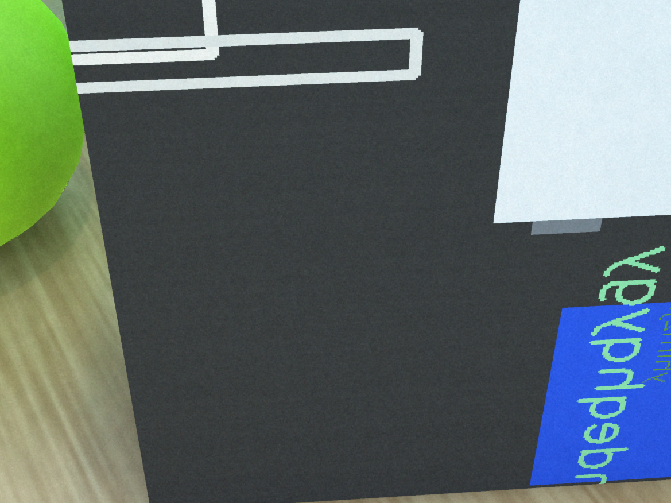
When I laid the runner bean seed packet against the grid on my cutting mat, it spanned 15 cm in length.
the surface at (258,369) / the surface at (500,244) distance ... 5.1 cm
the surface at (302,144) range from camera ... 18.1 cm
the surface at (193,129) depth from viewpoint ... 17.8 cm
